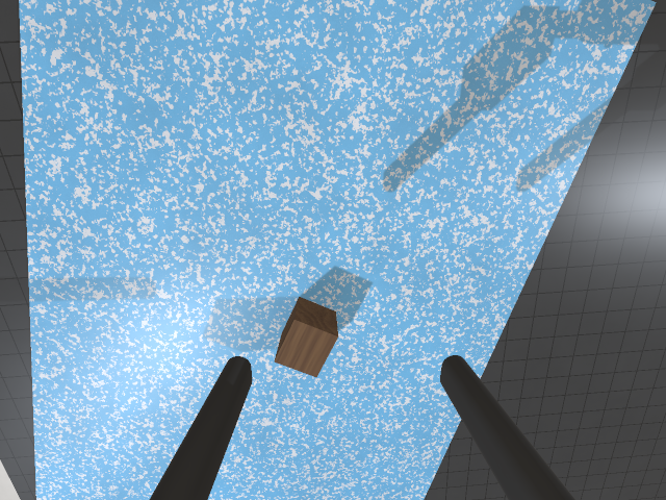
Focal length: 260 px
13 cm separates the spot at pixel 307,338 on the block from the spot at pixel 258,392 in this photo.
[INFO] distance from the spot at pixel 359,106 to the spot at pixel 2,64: 30 cm
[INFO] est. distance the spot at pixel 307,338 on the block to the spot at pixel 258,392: 13 cm
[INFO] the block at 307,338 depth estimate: 24 cm
